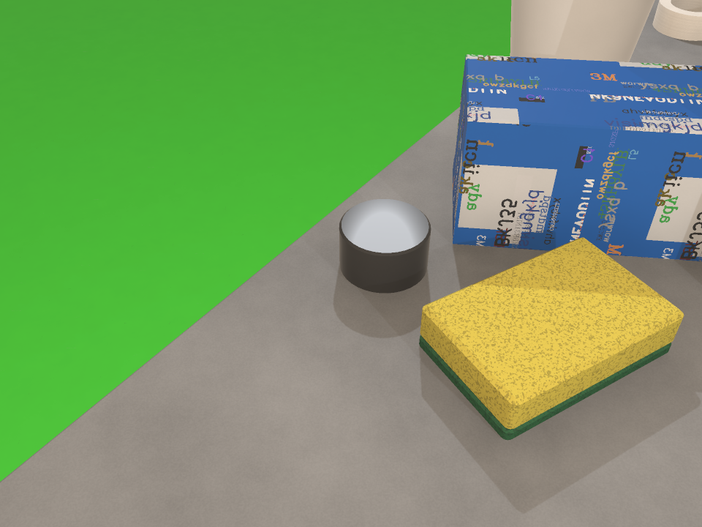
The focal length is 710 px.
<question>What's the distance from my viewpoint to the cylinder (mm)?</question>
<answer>~324 millimeters</answer>
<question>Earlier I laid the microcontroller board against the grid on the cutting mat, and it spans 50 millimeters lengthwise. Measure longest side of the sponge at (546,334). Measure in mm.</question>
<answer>~94 millimeters</answer>
